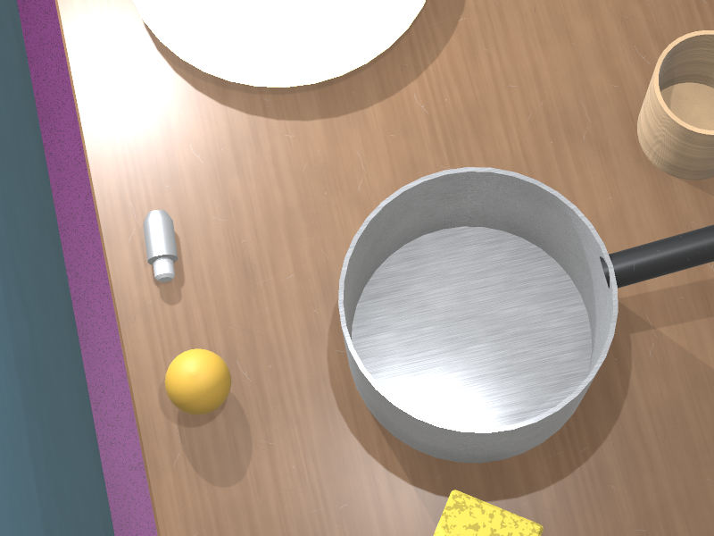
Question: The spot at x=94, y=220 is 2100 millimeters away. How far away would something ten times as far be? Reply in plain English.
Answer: It works out to 21000 millimeters.

